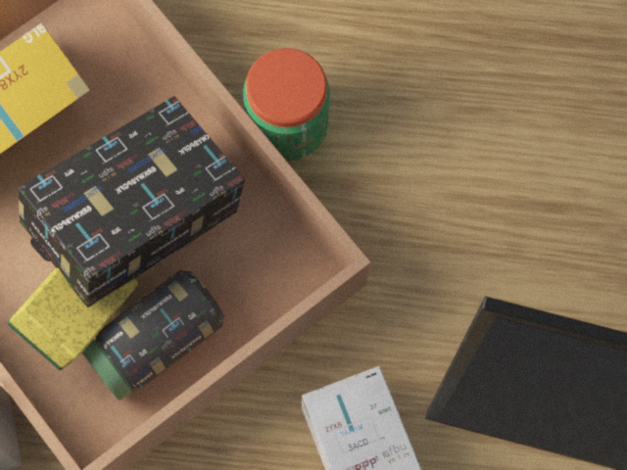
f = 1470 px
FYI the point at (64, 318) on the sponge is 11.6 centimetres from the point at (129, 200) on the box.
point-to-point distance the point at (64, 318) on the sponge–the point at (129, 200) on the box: 11.6 centimetres
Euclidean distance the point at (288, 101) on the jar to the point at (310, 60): 4.4 centimetres
